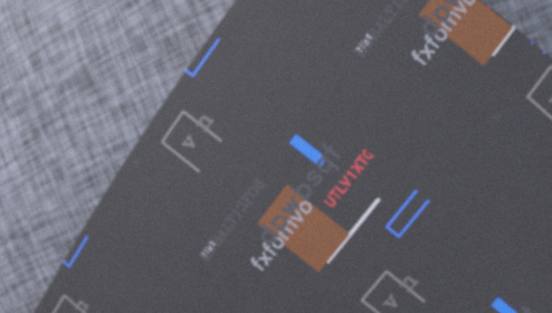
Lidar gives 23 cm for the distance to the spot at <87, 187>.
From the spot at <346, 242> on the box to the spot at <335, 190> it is 1.6 cm.
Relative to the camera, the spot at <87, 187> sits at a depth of 23 cm.
